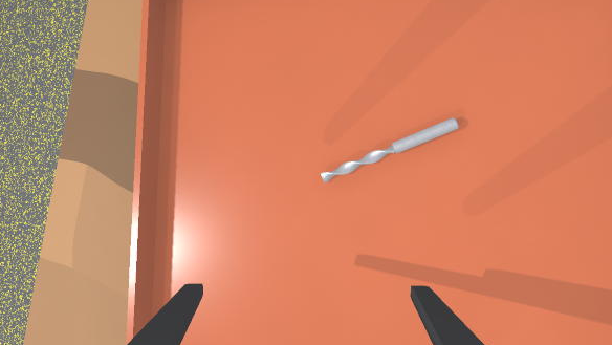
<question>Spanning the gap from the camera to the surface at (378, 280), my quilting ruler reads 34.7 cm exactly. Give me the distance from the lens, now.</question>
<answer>34.7 cm.</answer>
